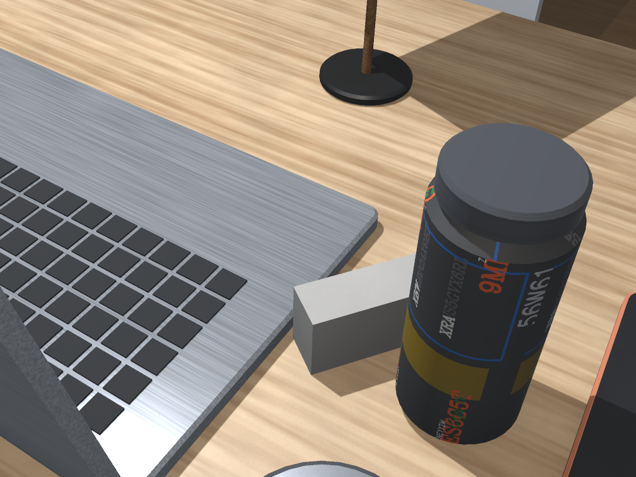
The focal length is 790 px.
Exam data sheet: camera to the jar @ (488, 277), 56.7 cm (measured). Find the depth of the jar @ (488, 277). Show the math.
Depth ≈ 56.7 cm (your figure)
So the depth is 56.7 cm.
